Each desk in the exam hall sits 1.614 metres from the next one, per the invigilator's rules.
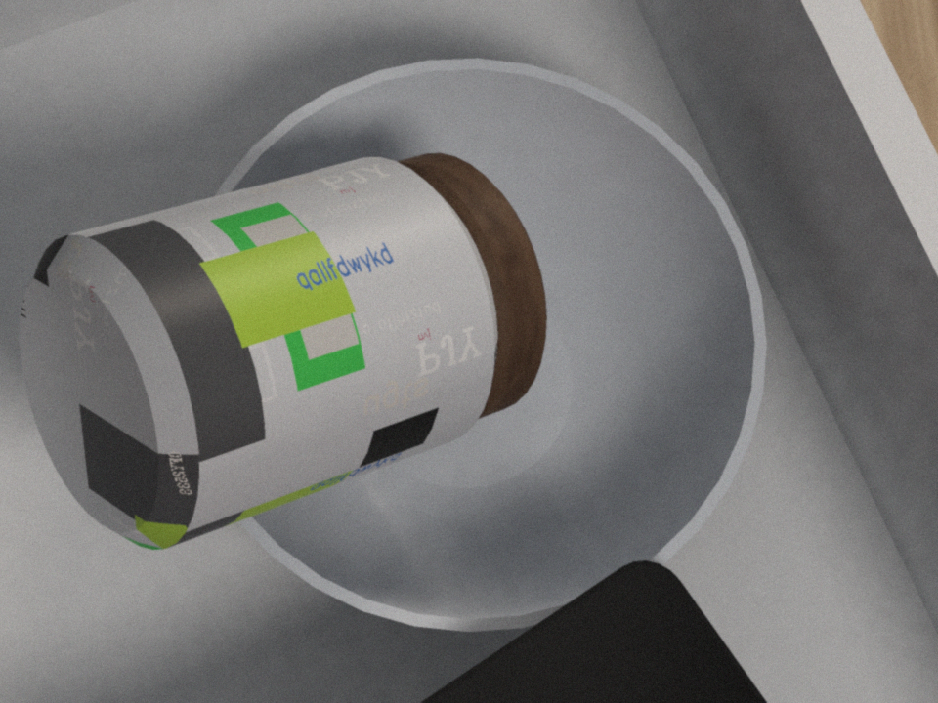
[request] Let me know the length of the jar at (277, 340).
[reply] Maybe 0.12 metres.
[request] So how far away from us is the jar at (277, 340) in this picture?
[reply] I'd estimate 0.429 metres.
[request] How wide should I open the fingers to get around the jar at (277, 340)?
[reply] My estimate is 0.069 metres.
